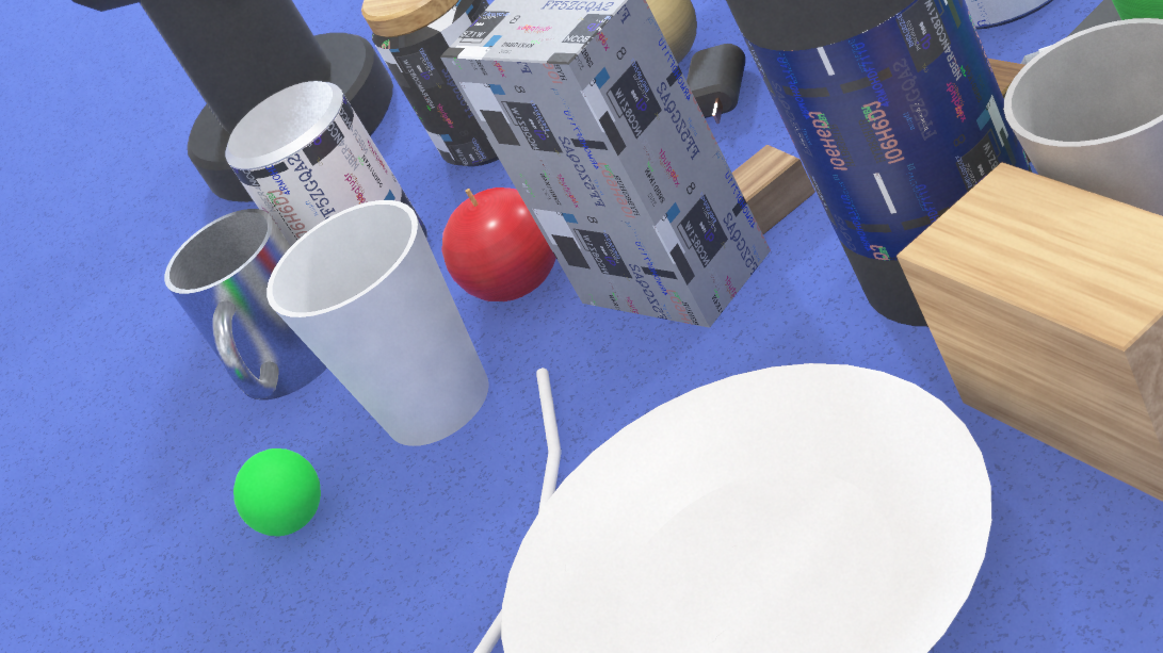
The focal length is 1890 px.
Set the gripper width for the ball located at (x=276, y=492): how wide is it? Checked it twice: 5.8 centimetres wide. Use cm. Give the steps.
True size = 5.8 cm (as stated)
Answer: 5.8 cm
